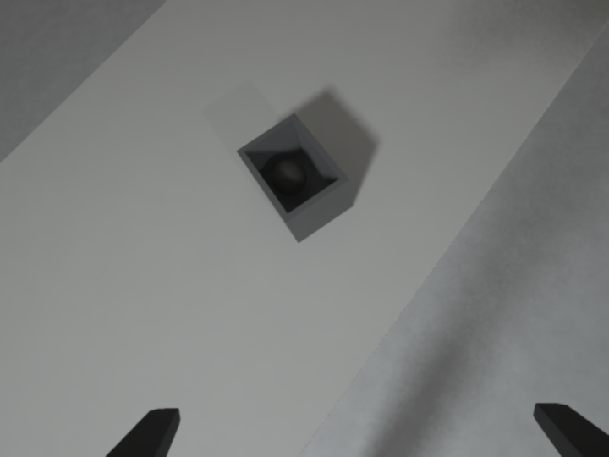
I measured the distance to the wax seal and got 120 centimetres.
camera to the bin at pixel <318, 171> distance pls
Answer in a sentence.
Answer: The camera is 42.2 centimetres from the bin at pixel <318, 171>.
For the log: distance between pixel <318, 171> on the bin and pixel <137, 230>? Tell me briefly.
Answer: Straight line: 23.2 centimetres.
